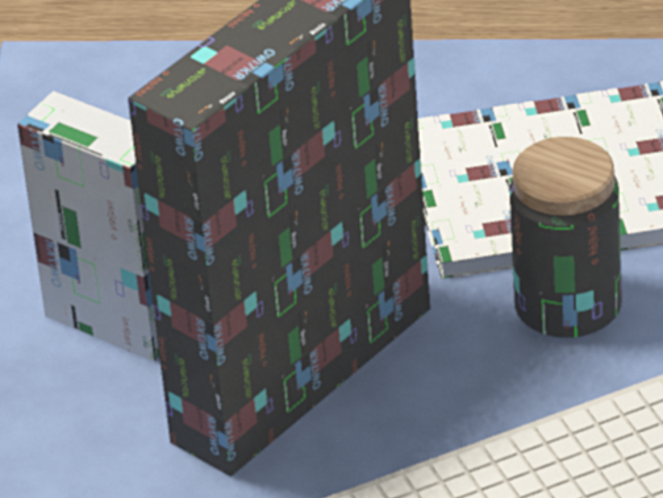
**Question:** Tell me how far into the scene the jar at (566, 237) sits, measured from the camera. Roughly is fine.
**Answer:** 2.7 metres, roughly.

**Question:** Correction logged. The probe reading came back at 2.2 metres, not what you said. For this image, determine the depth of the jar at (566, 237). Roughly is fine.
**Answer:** It's 2.2 metres away.

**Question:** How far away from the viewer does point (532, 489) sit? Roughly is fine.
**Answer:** That's 2.1 metres.

